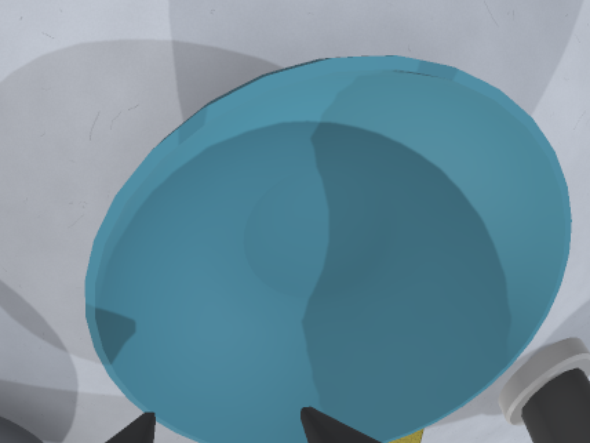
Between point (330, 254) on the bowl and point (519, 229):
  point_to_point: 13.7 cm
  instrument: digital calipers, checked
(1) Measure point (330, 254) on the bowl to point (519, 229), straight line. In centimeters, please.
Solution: 13.7
